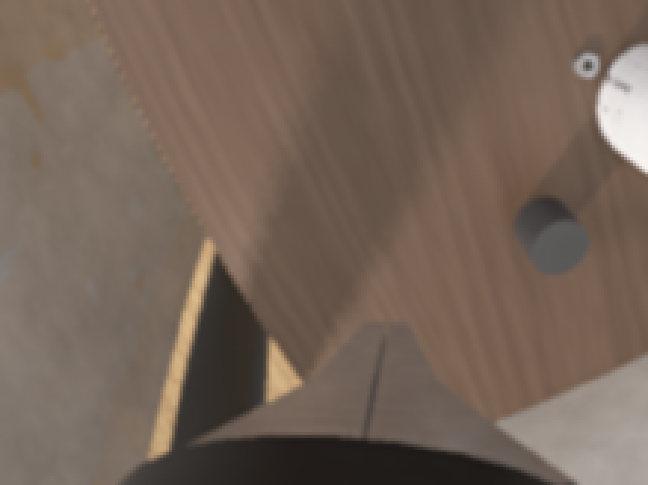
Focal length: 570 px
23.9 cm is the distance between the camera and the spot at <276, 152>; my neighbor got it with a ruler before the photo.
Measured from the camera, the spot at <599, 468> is 44.1 cm away.
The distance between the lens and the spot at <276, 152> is 23.9 cm.
